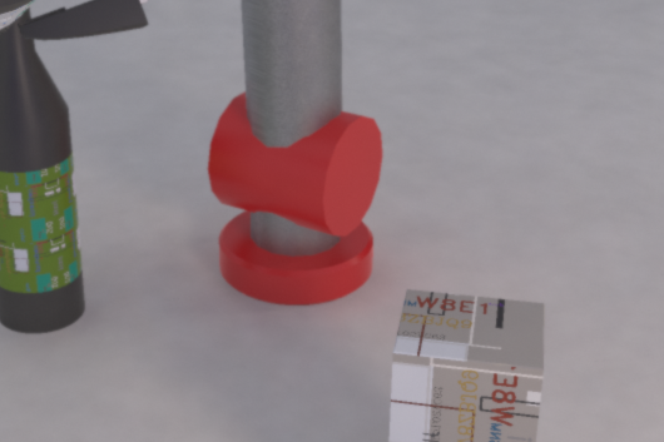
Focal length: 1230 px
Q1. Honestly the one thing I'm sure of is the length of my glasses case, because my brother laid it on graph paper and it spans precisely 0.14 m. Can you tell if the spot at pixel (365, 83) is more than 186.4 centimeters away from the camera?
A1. No.

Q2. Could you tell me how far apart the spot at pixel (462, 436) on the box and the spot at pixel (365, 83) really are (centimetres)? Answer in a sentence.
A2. A straight line from the spot at pixel (462, 436) on the box to the spot at pixel (365, 83) would be 87.2 centimeters long.

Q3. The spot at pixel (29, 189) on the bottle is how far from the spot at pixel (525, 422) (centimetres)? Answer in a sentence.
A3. The 3D distance between the spot at pixel (29, 189) on the bottle and the spot at pixel (525, 422) comes to 45 centimeters.

